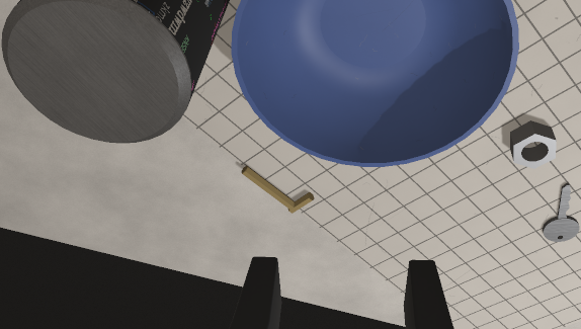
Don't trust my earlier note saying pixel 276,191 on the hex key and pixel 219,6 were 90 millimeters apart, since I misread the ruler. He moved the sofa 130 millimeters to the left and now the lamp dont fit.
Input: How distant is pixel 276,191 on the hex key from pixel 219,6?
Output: Straight-line distance, pixel 276,191 on the hex key to pixel 219,6: 170 millimeters.
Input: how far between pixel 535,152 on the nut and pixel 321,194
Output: In the real scene, pixel 535,152 on the nut and pixel 321,194 are separated by 149 millimeters, point to point.
